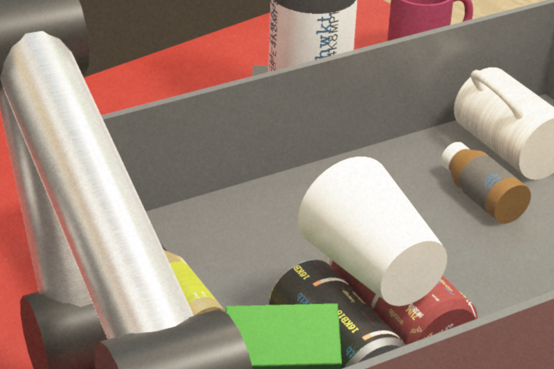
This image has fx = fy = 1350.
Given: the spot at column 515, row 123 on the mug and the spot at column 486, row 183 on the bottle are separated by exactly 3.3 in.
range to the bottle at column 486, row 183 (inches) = 50.9
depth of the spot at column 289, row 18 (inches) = 52.5
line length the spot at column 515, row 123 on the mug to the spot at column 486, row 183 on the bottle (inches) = 3.3
